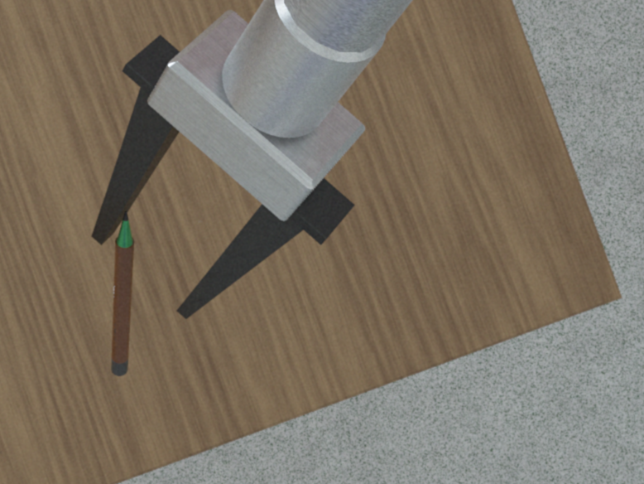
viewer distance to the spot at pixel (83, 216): 736 mm
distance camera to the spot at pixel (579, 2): 1590 mm
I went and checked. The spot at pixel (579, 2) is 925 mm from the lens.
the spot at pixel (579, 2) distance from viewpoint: 925 mm
